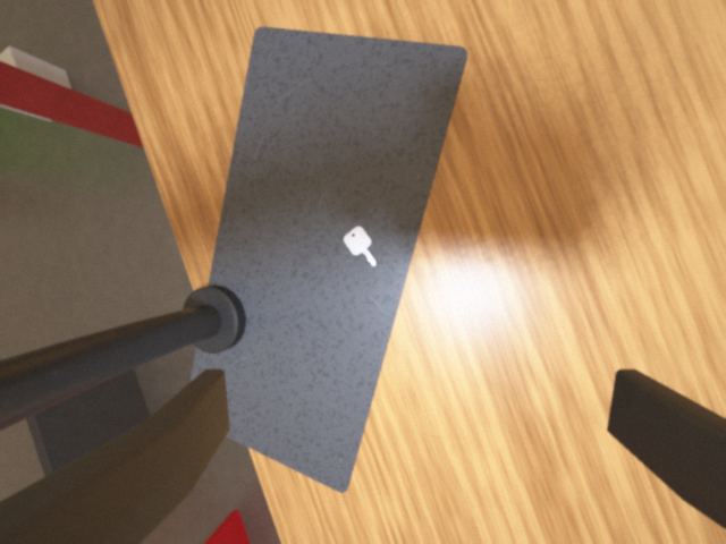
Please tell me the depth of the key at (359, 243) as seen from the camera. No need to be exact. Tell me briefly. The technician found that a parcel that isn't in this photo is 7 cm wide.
It's roughly 38 cm from the lens.
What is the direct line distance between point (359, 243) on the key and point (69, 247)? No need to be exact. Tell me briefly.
Close to 202 cm.
